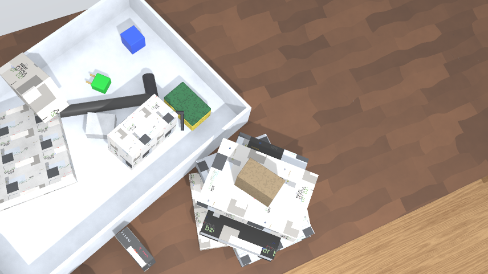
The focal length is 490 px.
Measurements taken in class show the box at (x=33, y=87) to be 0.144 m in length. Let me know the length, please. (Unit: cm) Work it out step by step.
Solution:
True span ≈ 14.4 cm (given)
There's nothing to calculate: the length is 14.4 cm.
